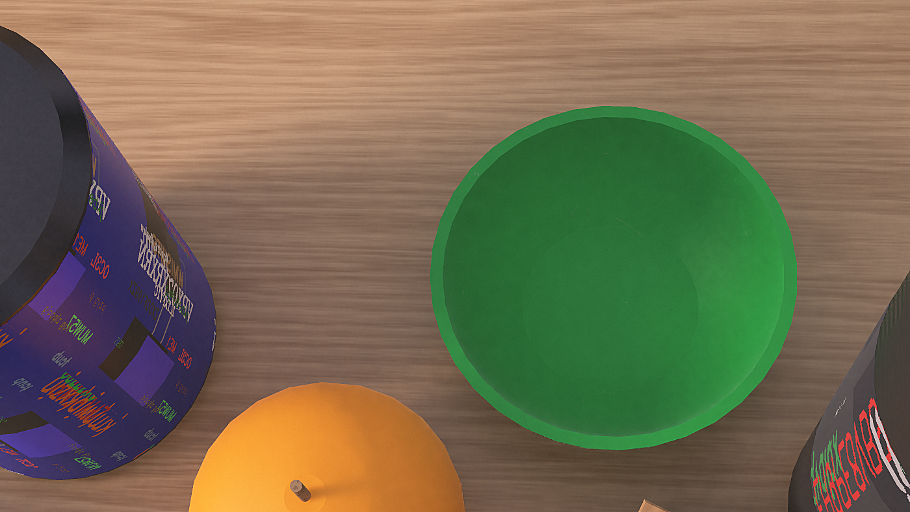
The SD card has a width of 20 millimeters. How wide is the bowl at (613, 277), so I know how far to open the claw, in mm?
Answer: Around 85 millimeters.
